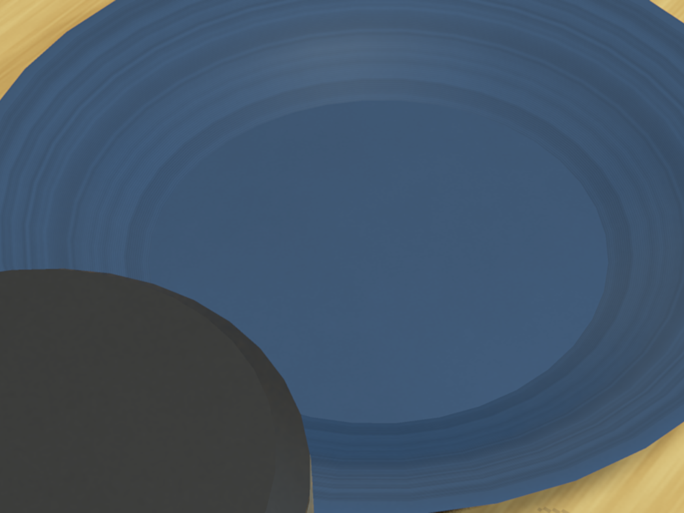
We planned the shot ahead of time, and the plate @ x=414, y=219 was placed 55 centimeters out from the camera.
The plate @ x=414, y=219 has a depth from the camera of 55 centimeters.
